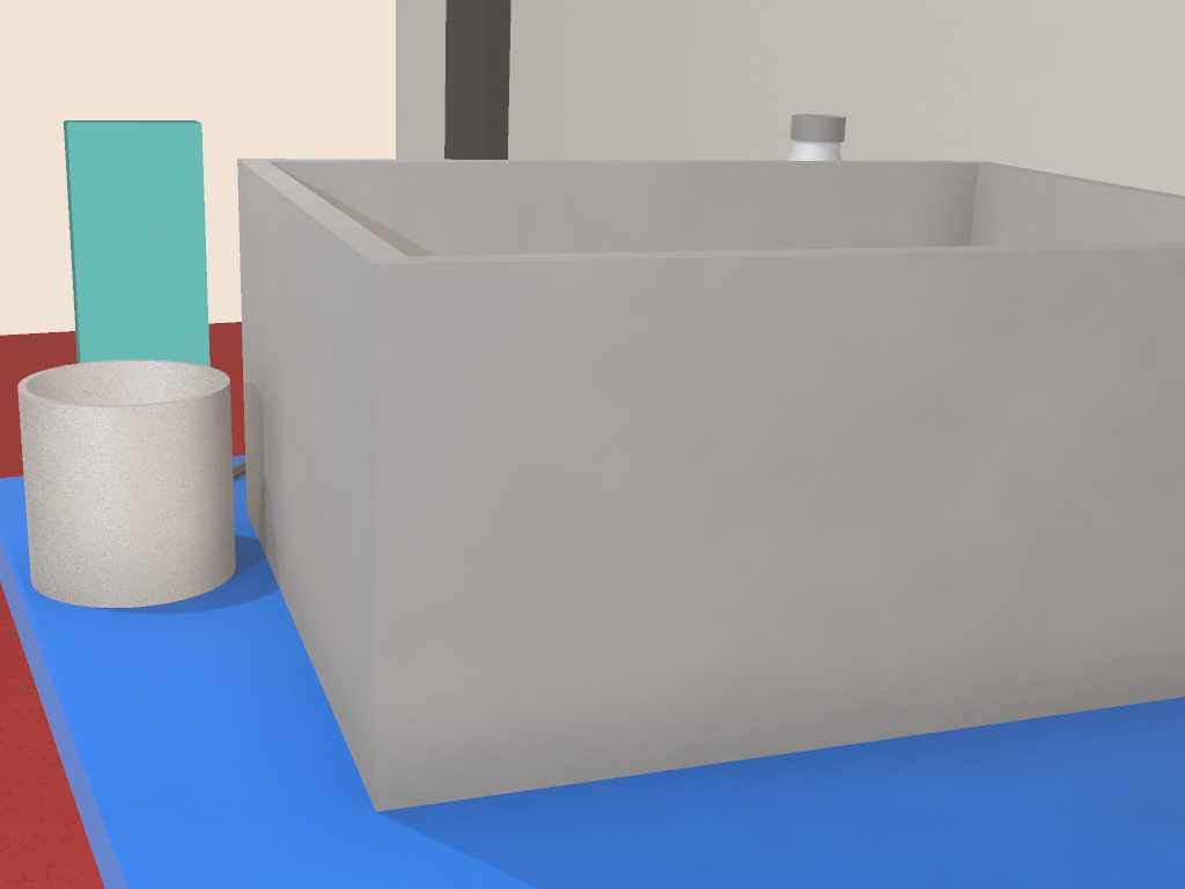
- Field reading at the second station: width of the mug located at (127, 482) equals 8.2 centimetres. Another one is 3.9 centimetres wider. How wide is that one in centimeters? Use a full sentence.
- Going by the figure you gave, it's 12.1 centimetres.
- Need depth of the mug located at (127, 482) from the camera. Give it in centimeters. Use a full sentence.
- The mug located at (127, 482) sits 60.3 centimetres from the camera.
